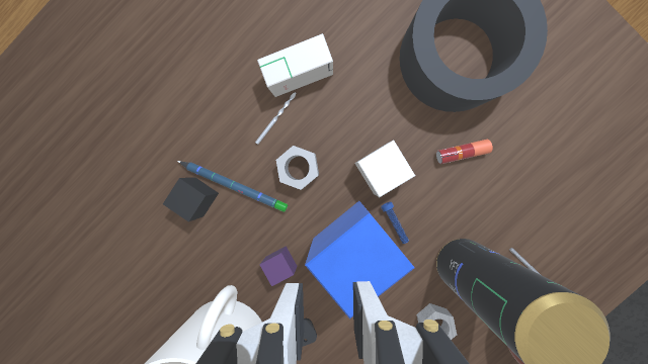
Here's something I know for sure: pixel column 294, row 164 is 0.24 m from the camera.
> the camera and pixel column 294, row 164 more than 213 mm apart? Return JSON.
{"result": true}
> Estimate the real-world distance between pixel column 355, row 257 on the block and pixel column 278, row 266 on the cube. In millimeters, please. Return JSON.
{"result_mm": 81}
